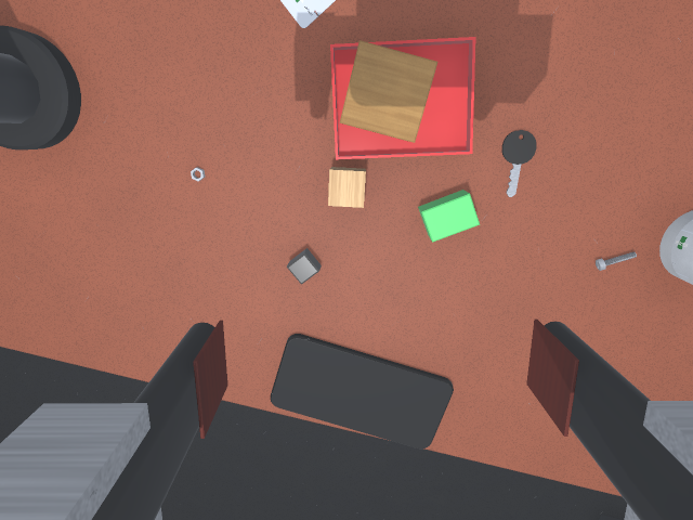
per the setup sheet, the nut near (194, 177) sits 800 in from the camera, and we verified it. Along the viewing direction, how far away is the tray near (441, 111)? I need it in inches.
14.3 in
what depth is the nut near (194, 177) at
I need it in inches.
That 800 in doesn't fit this picture. I'd estimate 15 in.
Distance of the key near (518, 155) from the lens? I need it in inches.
14.6 in
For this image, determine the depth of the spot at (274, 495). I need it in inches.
53.1 in
